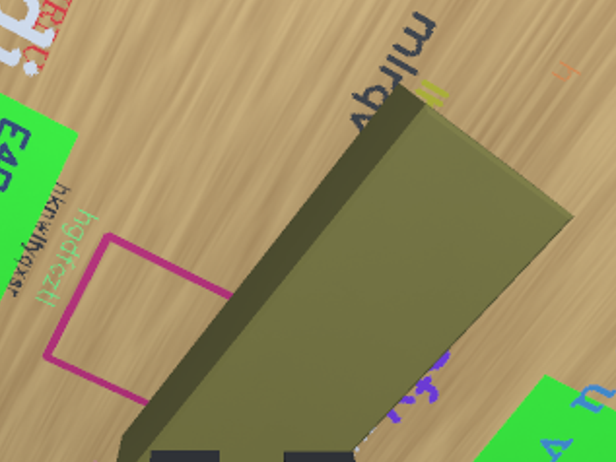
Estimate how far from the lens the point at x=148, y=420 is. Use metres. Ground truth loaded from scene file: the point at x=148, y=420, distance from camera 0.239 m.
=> It's 0.239 m.
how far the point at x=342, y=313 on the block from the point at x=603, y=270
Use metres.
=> It comes to 0.093 m.
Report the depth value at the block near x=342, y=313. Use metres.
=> It's 0.21 m away.
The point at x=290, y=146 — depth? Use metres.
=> 0.229 m.
